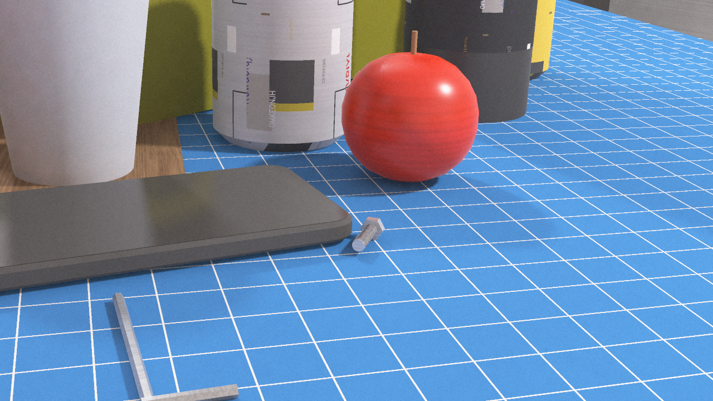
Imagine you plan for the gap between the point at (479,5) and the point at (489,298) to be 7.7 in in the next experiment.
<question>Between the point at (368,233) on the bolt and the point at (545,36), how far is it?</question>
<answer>13.4 in.</answer>
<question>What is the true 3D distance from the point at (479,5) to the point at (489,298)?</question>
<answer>9.6 in.</answer>
